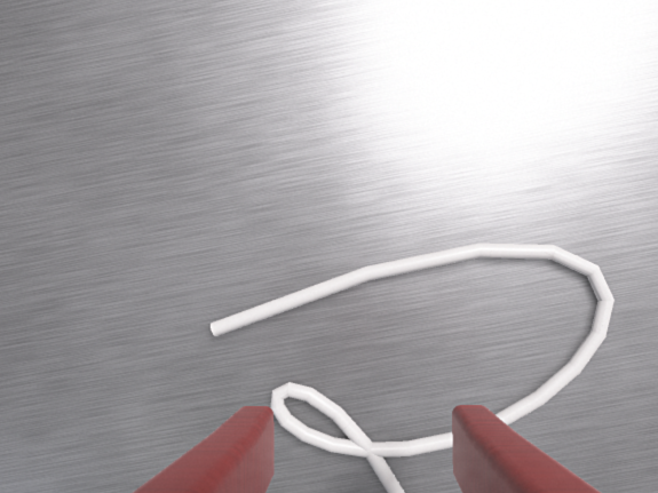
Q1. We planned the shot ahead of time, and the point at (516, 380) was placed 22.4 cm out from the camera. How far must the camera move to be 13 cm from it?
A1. 9.4 cm.

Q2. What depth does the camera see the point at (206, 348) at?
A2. 23.1 cm.

